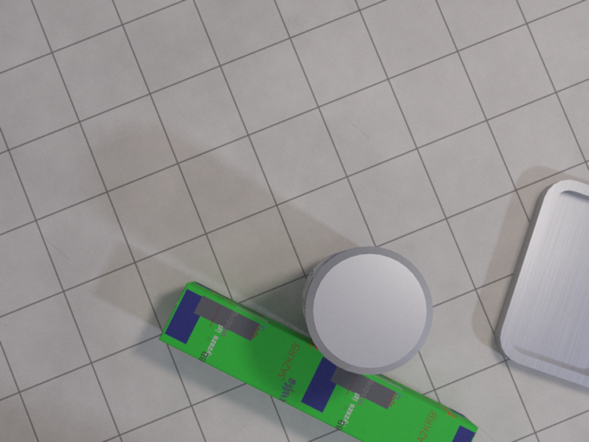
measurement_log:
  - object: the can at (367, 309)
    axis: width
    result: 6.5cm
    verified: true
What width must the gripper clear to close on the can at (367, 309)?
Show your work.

Actual size = 6.5 cm (as stated)
There's nothing to calculate: the width is 6.5 cm.
